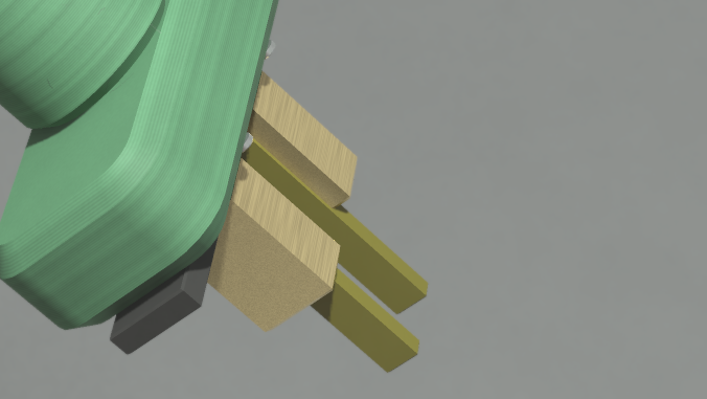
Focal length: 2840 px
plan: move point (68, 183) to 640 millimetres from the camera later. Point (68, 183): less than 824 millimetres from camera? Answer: Yes
